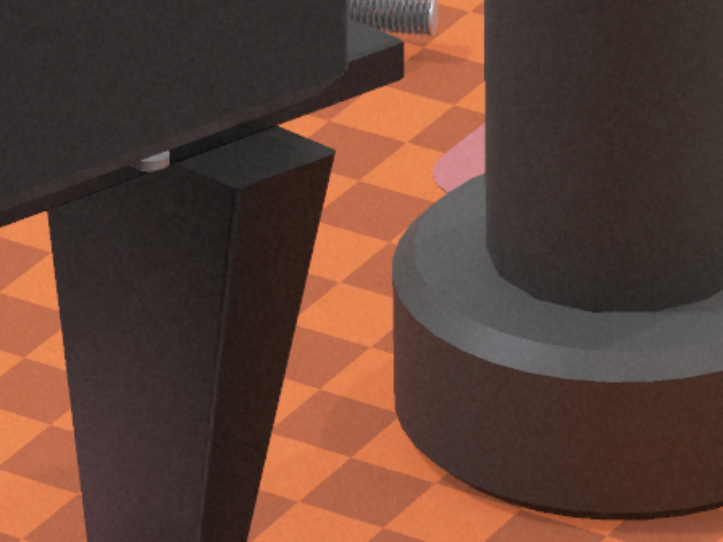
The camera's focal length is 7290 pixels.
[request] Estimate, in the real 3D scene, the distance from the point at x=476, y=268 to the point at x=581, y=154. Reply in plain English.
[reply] Straight line: 40 mm.
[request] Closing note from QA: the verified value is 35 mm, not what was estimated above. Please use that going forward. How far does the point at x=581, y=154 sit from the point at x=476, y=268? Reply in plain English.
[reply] I get 35 mm.
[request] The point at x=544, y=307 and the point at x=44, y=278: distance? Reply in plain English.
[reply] I get 110 mm.
